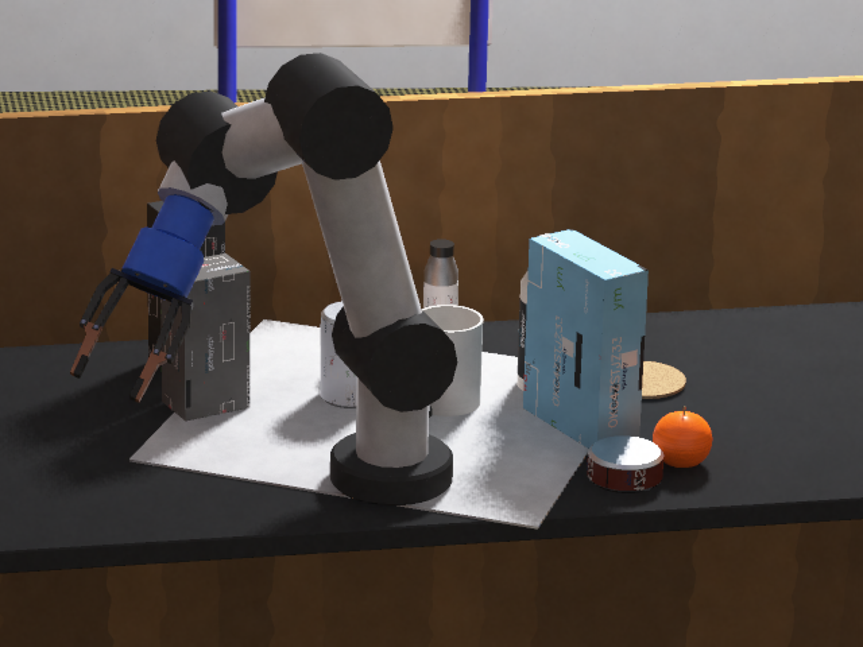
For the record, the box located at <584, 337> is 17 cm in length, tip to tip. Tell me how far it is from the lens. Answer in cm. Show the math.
Actual span ≈ 17.0 cm (as stated)
Edge pixels: (581, 443), (589, 239)
Span in pixels = √((589 - 581)² + (443 - 239)²) = 204 px
Focal length ≈ 3350 px
Depth = focal length · actual span / span in pixels = 3350 · 17.0 / 204 = 279.2 cm
